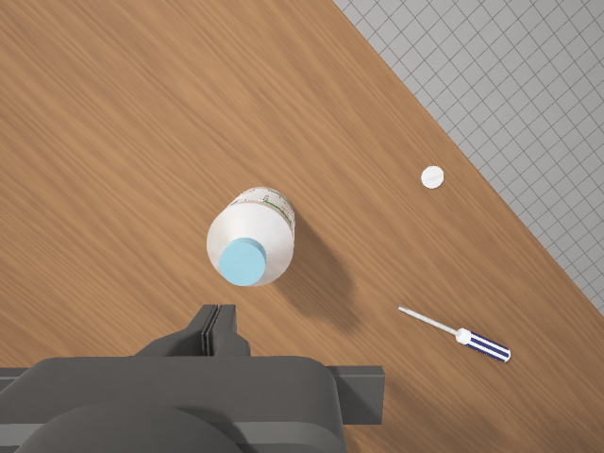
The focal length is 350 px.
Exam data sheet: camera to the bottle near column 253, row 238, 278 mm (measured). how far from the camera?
278 mm

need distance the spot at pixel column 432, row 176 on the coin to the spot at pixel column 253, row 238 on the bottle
234 mm

